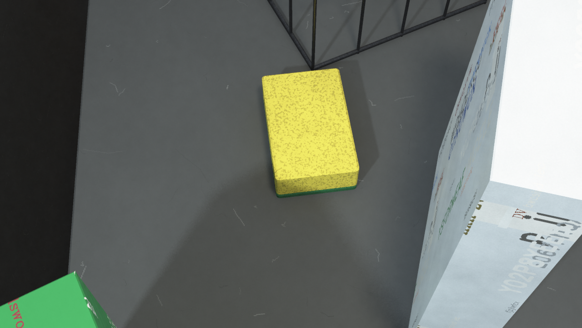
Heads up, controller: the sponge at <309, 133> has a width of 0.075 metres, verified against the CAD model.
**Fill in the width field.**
0.075 metres.

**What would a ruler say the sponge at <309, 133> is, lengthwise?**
0.118 metres.

